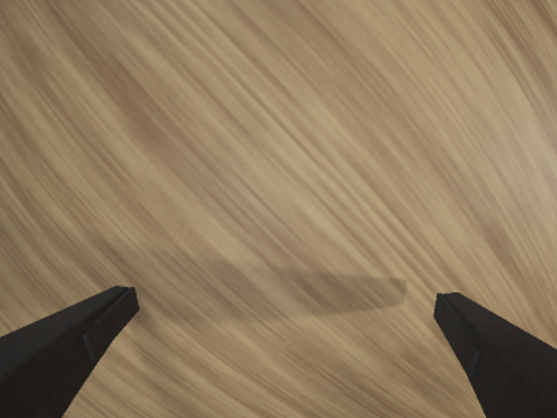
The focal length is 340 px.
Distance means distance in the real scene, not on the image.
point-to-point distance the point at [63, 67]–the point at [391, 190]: 11.6cm
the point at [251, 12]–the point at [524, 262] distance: 13.5cm
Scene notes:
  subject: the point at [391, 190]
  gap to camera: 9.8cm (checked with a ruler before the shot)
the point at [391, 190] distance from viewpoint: 9.8cm
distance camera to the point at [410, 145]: 9.4cm
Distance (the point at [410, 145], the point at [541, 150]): 5.4cm
